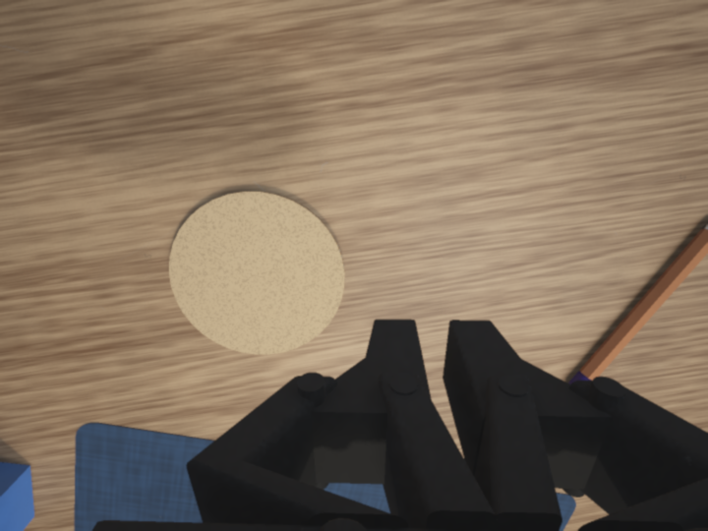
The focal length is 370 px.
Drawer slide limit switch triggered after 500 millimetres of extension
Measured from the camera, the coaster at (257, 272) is 207 millimetres away.
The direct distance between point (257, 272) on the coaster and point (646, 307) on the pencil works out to 227 millimetres.
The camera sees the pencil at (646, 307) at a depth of 219 millimetres.
